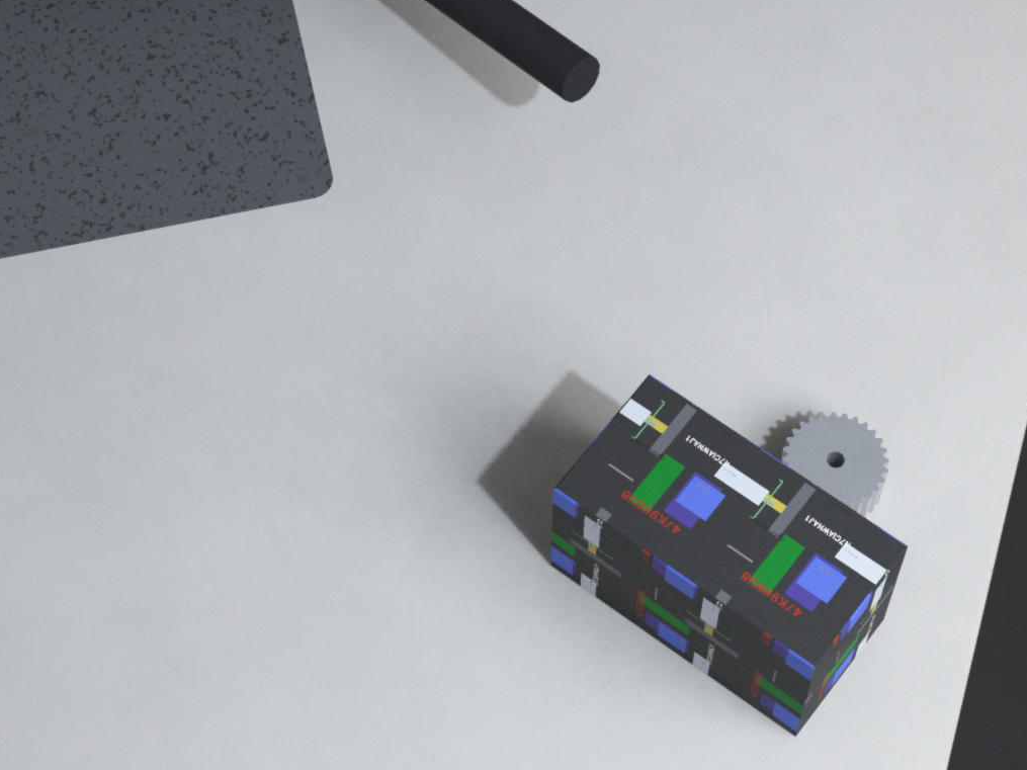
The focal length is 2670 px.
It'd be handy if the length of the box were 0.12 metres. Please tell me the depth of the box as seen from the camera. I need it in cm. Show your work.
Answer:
Physical span ≈ 13.4 cm
Opposite edges: (583, 453), (861, 648)
Apparent span = √((861 - 583)² + (648 - 453)²) = 340 px
Depth = focal length · physical span / apparent span = 2670 · 13.4 / 340 = 105.2 cm
